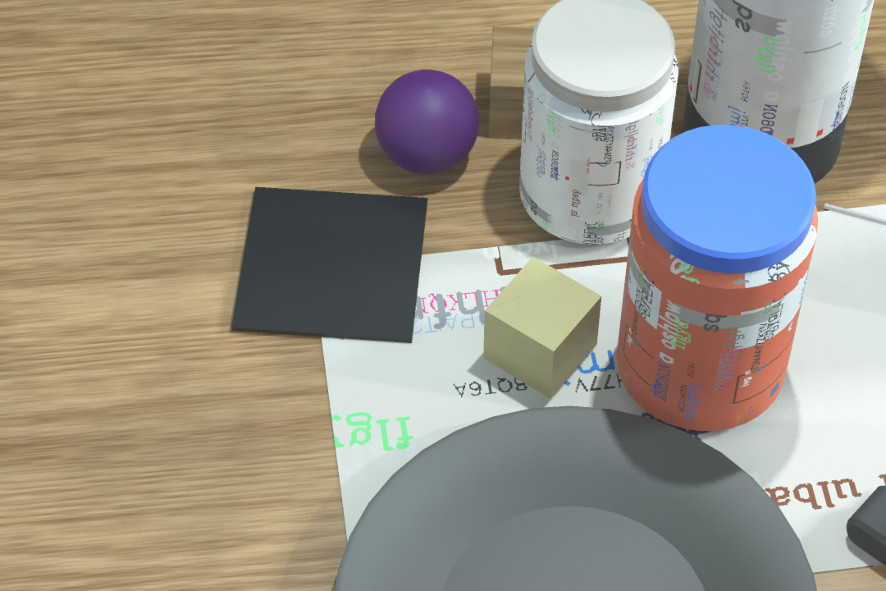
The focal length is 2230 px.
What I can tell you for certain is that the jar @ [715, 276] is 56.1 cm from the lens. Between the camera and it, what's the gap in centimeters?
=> 56.1 cm.
